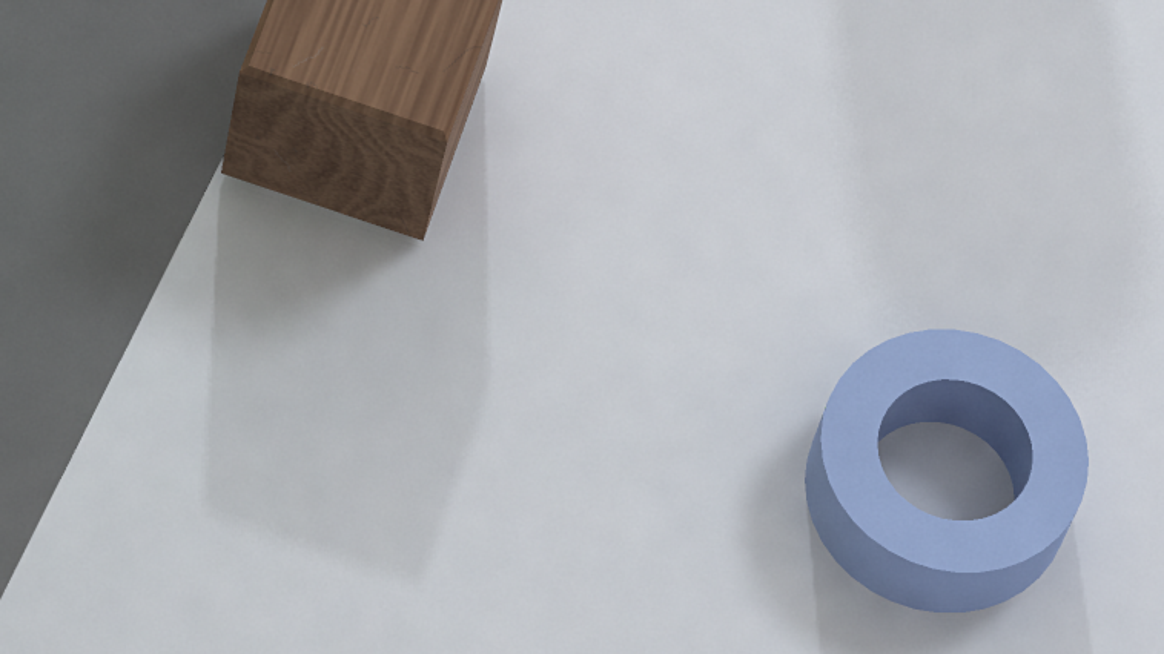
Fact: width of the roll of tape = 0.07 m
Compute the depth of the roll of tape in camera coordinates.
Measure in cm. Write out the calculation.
Actual size ≈ 7.0 cm, as given
Edge pixels: (824, 410), (1066, 531)
Apparent size = √((1066 - 824)² + (531 - 410)²) = 271 px
Focal length ≈ 6250 px
Depth = focal length × actual size / apparent size = 6250 × 7.0 / 271 = 161.4 cm
